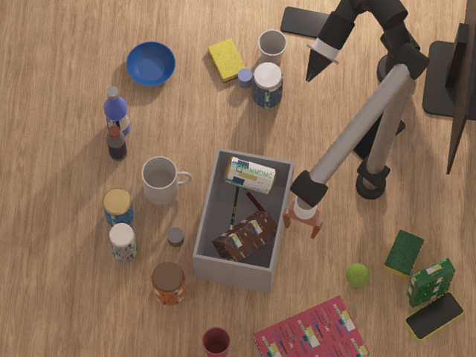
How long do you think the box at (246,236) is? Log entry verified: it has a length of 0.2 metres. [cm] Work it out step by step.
True size = 20.0 cm (as stated)
There's nothing to calculate: the length is 20.0 cm.
